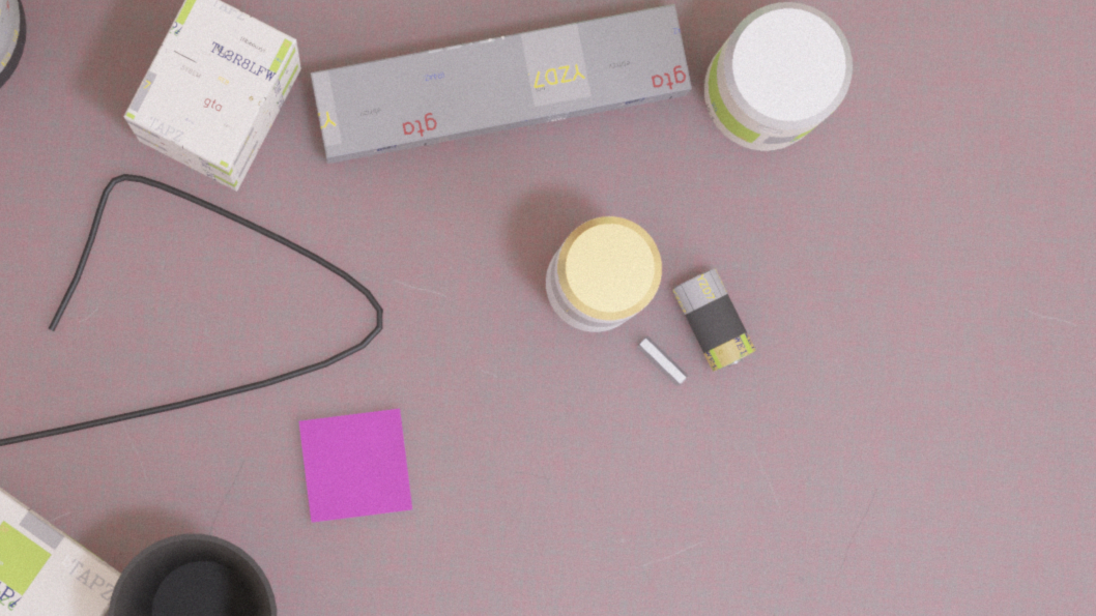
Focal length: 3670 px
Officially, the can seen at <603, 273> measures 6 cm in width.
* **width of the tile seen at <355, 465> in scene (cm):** 6
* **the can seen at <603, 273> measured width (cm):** 6
